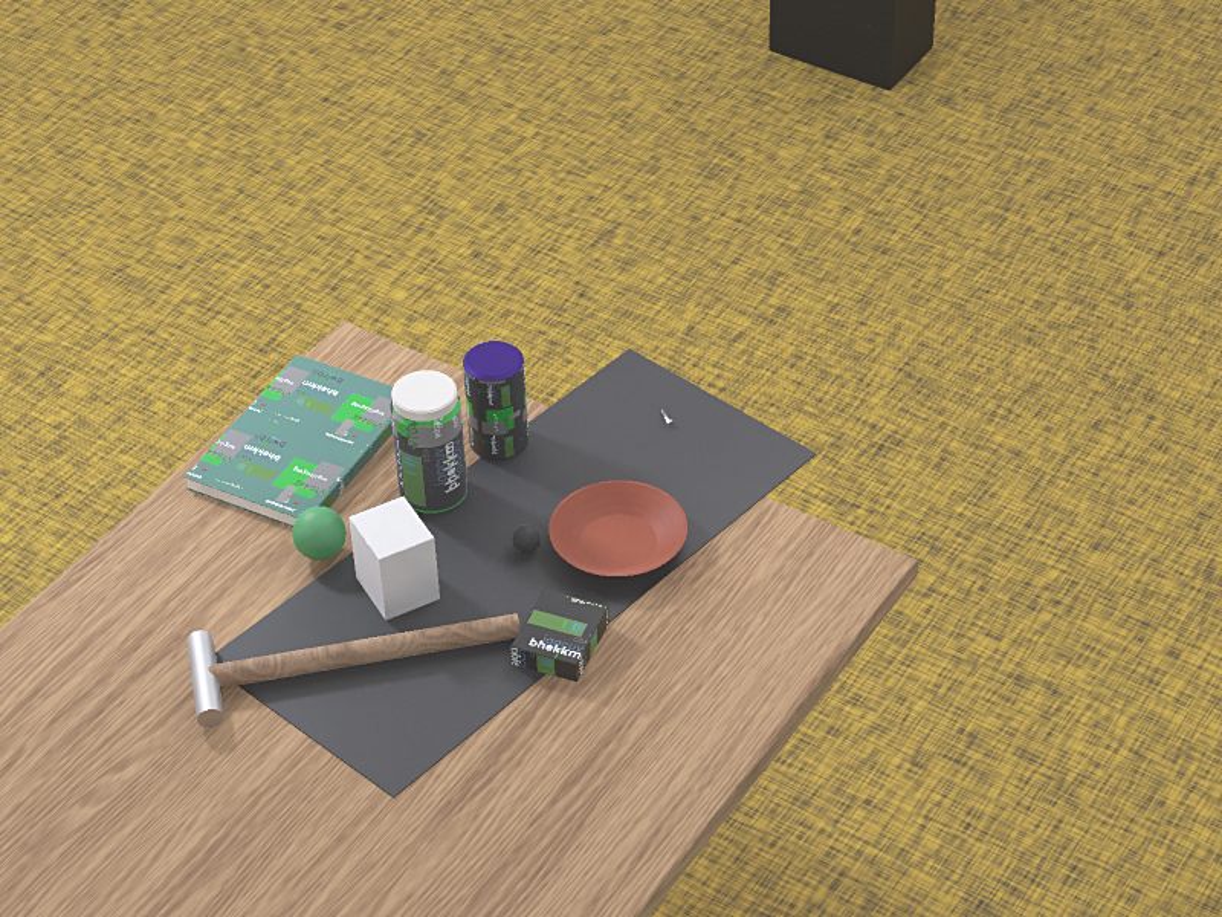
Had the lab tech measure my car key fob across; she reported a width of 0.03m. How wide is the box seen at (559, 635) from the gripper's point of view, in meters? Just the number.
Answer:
0.08
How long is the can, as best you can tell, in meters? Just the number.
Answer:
0.13
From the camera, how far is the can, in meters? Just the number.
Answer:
2.85
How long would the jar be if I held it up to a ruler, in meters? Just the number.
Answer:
0.16
